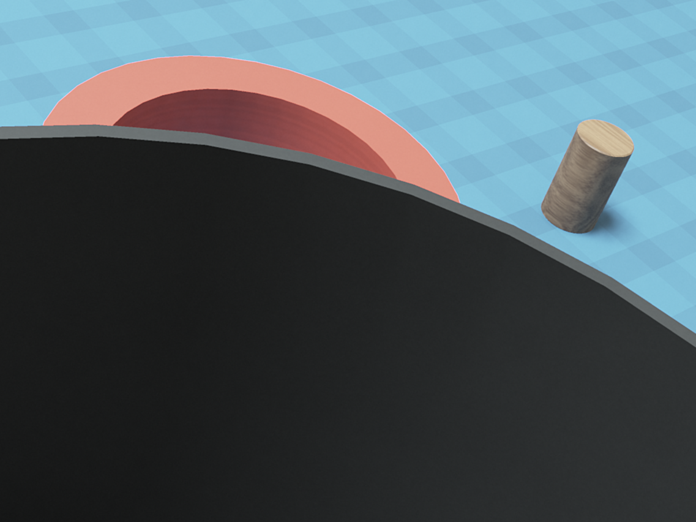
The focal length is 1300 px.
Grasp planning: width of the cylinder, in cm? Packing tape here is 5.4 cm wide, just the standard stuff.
roughly 1.8 cm

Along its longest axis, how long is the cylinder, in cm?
roughly 3.6 cm

